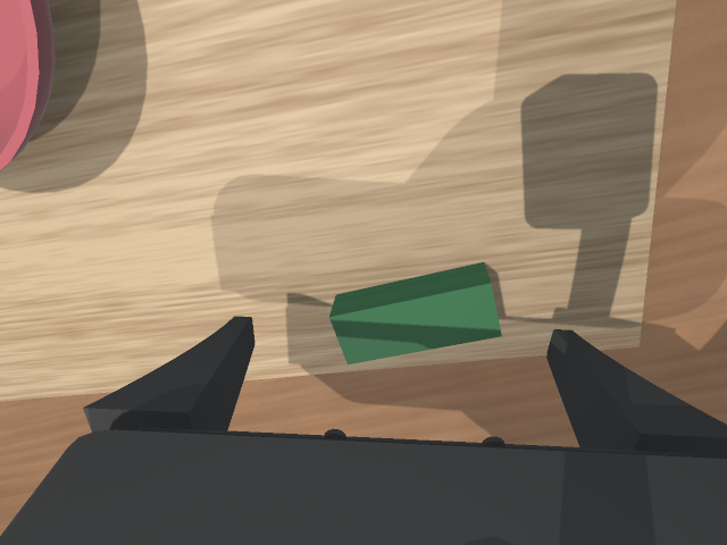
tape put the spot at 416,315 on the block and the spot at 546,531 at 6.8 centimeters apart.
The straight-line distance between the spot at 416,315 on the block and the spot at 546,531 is 6.8 centimeters.
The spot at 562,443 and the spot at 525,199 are 9 centimeters apart.
